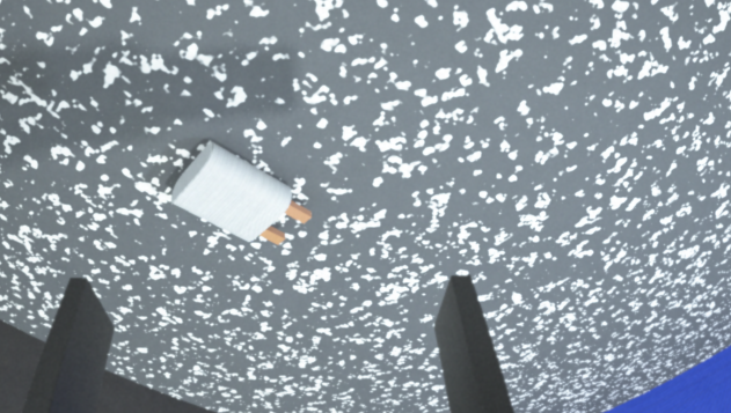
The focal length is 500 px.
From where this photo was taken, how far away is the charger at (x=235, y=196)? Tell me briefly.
Somewhere near 228 millimeters.

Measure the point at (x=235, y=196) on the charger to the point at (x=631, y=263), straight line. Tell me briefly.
It's about 300 millimeters.

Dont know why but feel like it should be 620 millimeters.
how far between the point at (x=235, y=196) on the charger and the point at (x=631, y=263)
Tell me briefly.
Close to 300 millimeters.

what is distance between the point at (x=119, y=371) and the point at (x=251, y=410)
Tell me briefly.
I'd say 141 millimeters.

